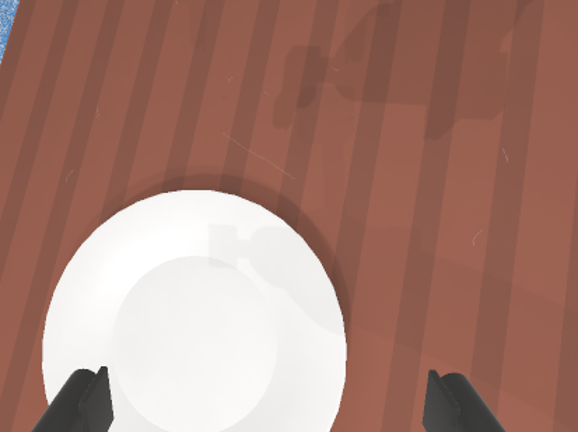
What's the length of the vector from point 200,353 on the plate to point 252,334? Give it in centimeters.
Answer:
4.5 cm
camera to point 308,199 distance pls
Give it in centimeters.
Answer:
34.5 cm
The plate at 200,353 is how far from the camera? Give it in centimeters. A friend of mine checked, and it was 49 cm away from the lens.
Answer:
49 cm
